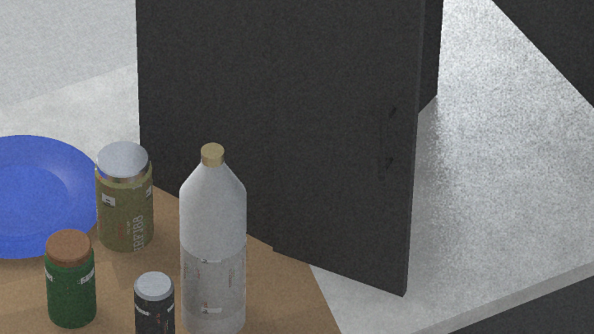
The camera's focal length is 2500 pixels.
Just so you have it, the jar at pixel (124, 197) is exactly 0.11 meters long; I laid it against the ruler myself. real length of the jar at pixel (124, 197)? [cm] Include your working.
Real size ≈ 11.0 cm (as stated)
There's nothing to calculate: the length is 11.0 cm.
